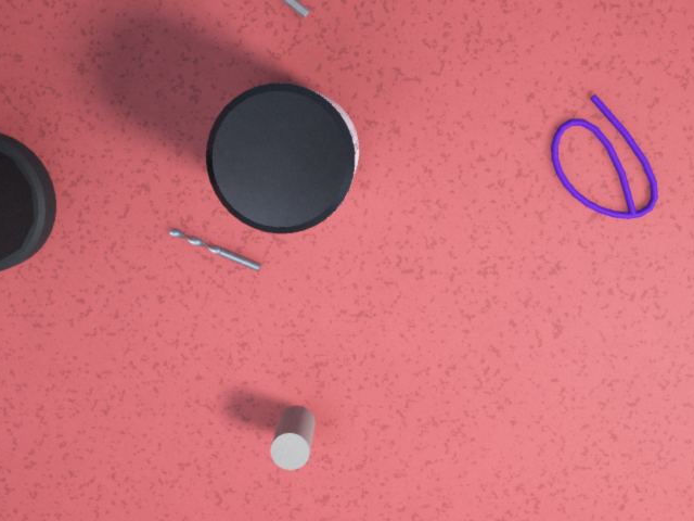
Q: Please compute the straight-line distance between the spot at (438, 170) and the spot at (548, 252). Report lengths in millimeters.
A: It comes to 88 millimetres.
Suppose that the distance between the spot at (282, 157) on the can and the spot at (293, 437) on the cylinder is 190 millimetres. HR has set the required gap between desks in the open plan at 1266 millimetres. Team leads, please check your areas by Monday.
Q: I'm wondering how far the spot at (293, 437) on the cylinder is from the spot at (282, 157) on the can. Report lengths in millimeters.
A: It comes to 190 millimetres.
